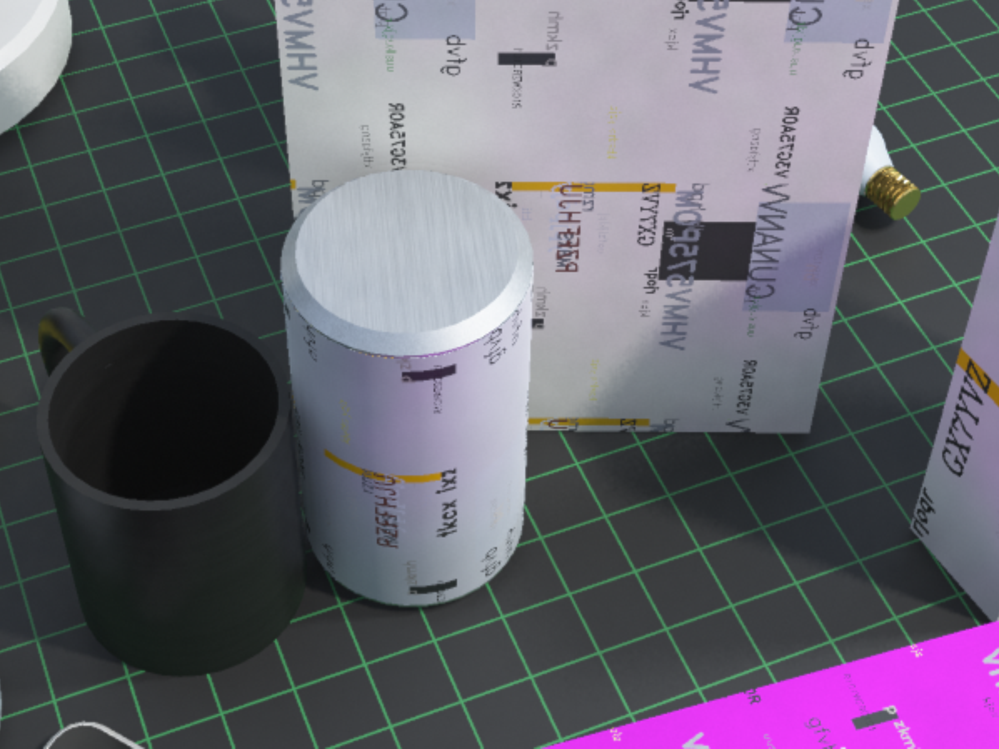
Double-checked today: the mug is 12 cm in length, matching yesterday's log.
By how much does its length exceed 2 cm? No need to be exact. 10 cm
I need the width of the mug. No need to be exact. 8 cm
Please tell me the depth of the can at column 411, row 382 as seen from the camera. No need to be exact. 59 cm
